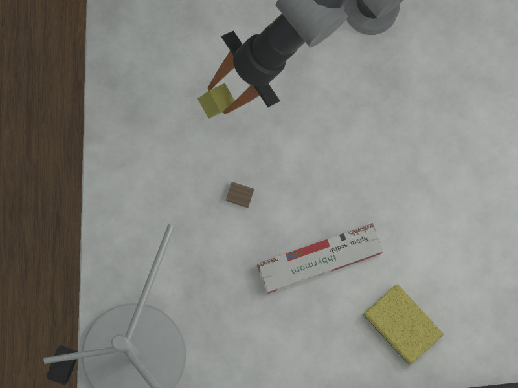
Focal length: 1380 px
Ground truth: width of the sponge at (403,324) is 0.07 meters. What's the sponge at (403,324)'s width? 0.07 meters.
